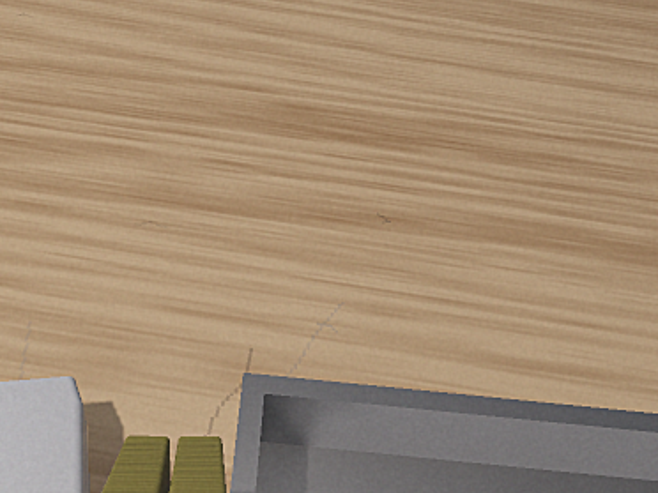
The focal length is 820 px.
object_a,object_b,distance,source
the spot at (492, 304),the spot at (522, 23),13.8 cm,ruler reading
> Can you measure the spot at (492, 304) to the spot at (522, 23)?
According to the information above, 13.8 cm.
